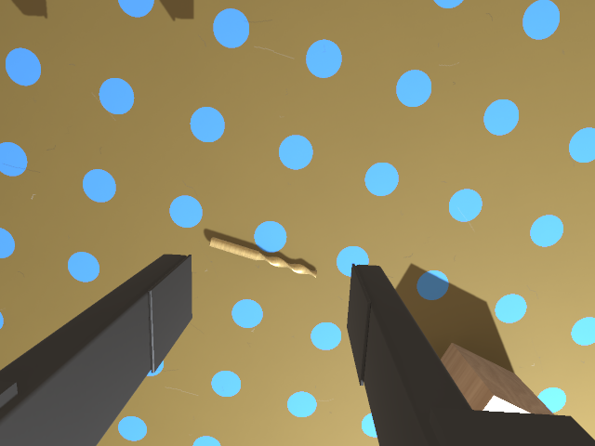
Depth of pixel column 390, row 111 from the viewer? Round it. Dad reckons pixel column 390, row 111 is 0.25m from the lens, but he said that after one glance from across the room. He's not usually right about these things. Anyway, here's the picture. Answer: 0.2m
